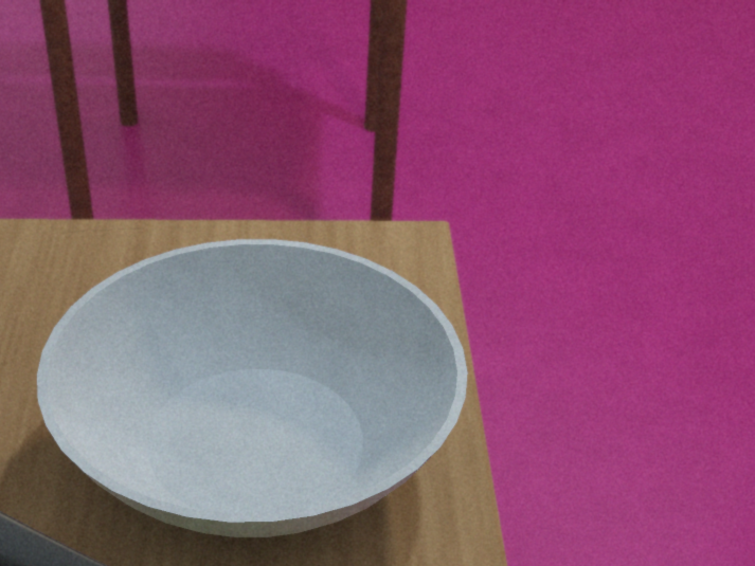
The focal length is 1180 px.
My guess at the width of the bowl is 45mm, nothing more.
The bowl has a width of 129mm.
